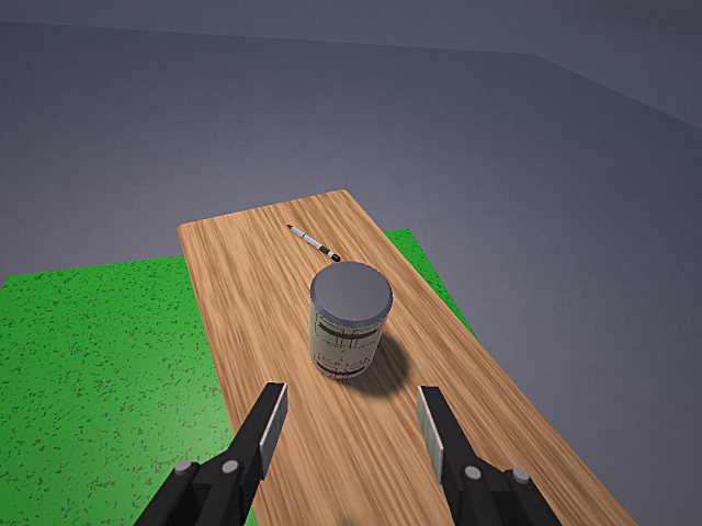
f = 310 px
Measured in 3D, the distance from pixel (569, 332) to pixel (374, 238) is 117 centimeters.
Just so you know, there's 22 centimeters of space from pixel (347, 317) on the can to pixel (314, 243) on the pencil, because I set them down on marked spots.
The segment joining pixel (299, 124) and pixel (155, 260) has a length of 209 centimeters.
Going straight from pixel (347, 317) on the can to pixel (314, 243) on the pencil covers 22 centimeters.
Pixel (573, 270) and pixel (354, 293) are 162 centimeters apart.
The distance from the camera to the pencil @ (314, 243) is 45 centimeters.
